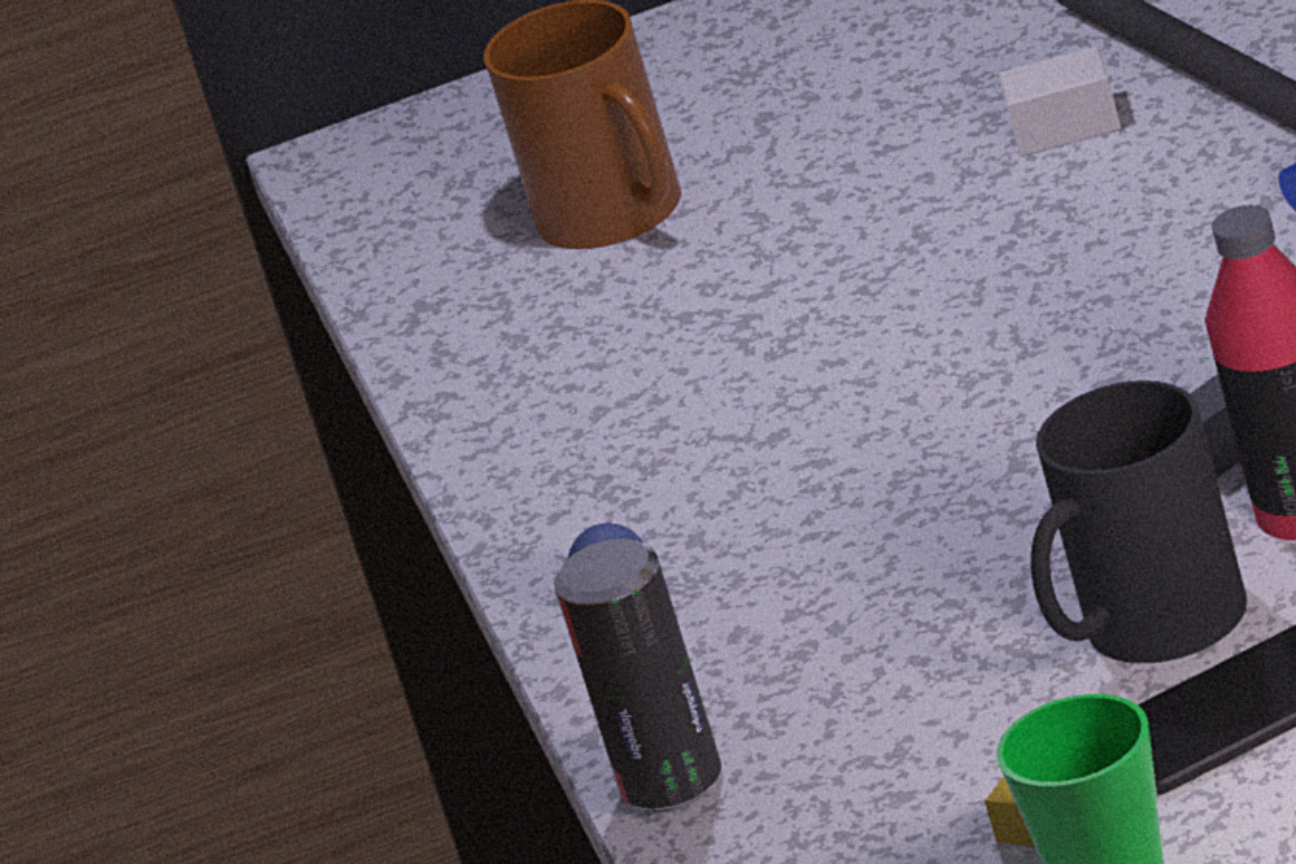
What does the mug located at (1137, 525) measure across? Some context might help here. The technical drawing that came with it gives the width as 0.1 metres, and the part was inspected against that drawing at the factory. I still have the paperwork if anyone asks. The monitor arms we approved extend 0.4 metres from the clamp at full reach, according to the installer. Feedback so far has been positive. 0.1 metres
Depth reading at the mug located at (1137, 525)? about 3.81 metres
